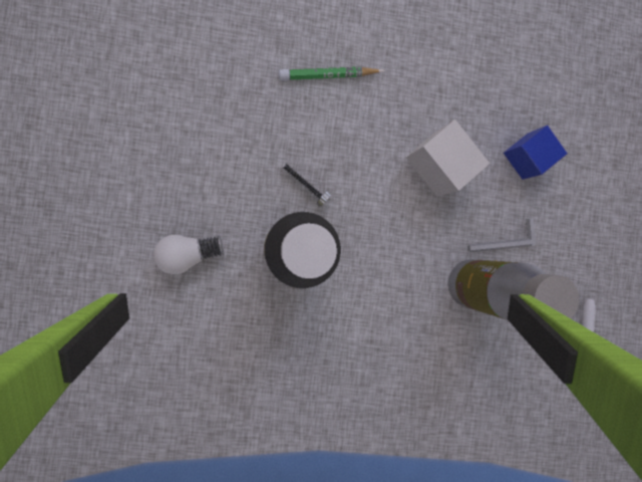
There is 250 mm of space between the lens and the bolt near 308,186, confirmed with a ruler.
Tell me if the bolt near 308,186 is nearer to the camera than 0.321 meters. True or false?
True.
